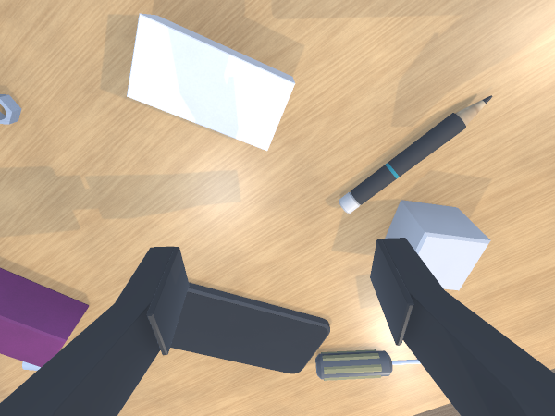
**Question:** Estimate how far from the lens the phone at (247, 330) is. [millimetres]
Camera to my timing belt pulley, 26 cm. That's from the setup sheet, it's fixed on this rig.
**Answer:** 231 millimetres.

